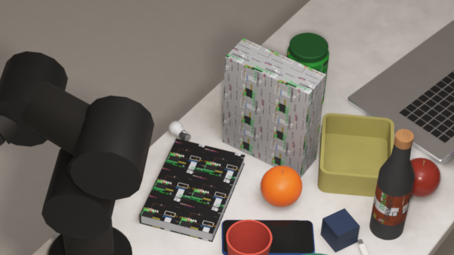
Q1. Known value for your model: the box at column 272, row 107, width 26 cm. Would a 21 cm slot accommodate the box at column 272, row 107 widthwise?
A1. No.

